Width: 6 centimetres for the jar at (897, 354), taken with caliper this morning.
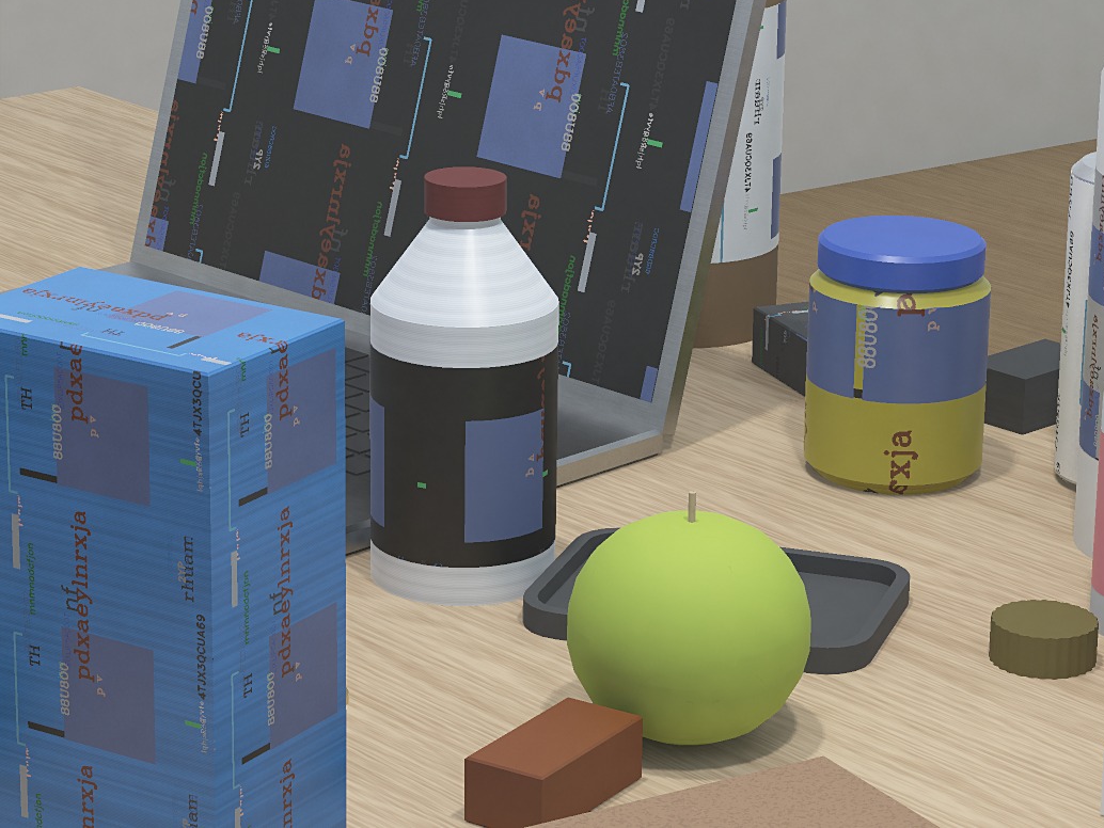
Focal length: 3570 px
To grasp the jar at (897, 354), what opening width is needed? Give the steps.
True size = 6.0 cm (your figure)
So the width is 6.0 cm.
